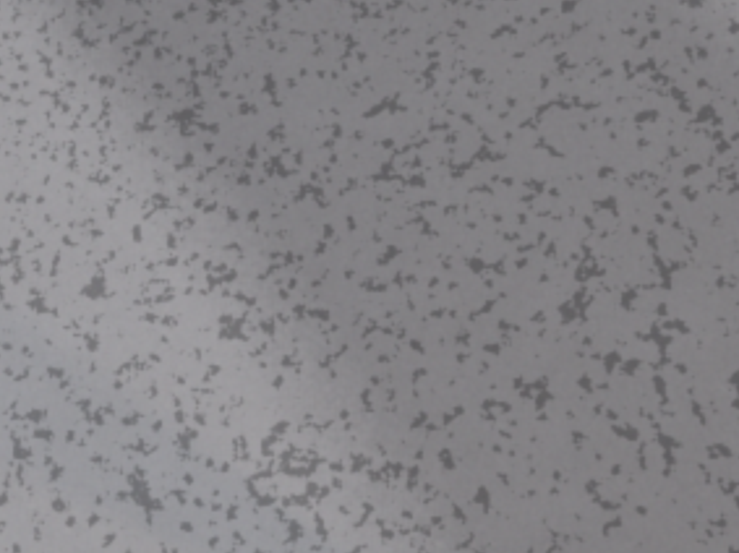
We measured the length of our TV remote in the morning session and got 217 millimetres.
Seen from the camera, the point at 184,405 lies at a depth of 153 millimetres.
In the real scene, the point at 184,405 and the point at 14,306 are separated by 40 millimetres, point to point.
